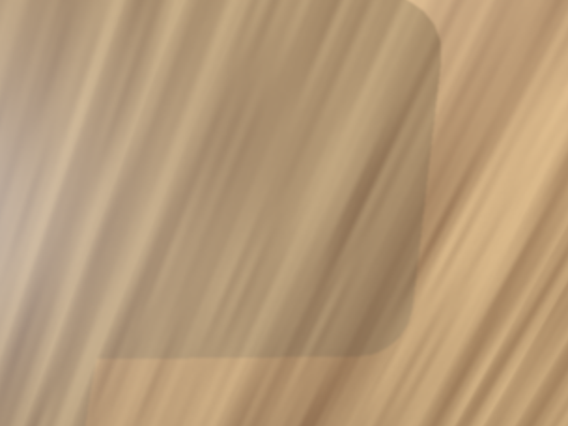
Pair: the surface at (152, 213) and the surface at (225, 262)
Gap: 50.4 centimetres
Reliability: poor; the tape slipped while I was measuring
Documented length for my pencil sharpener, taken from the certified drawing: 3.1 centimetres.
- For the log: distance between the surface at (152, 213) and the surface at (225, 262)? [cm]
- ~0.9 centimetres.
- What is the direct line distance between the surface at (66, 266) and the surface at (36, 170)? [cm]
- ~1.1 centimetres.
